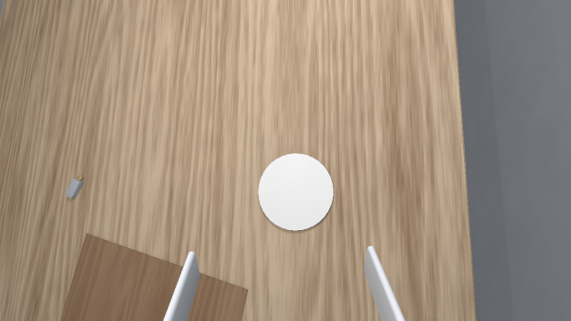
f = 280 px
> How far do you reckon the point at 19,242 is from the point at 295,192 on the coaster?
~45.2 centimeters
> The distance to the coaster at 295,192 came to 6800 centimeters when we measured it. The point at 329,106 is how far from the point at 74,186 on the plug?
~39.3 centimeters
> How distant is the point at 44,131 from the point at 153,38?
~24.1 centimeters
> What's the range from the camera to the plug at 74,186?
~41.7 centimeters
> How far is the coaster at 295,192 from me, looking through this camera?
I think there's been a mix-up: it looks like 33.8 centimeters, not 6800 centimeters.
